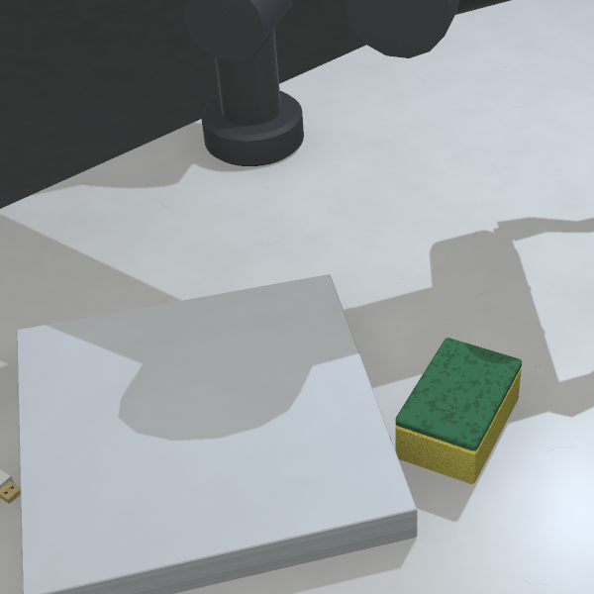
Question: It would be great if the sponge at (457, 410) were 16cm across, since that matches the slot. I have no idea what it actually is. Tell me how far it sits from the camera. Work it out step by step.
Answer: Real size ~ 6.7 cm
Opposite edges: (415, 387), (501, 430)
Size in the image = sqrt((501 - 415)**2 + (430 - 387)**2) = 96 px
Focal length ~ 1090 px
Distance from the camera = focal length * real size / size in the image = 1090 * 6.7 / 96 = 76.1 cm
